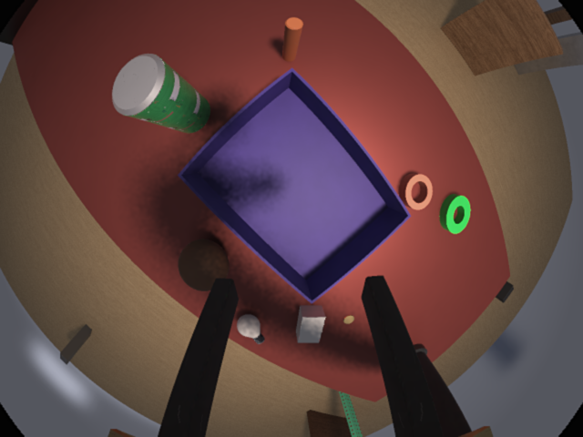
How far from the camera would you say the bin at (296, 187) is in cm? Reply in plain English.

About 27 cm.

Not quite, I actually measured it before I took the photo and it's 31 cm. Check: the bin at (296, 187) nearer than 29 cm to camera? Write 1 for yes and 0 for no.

0

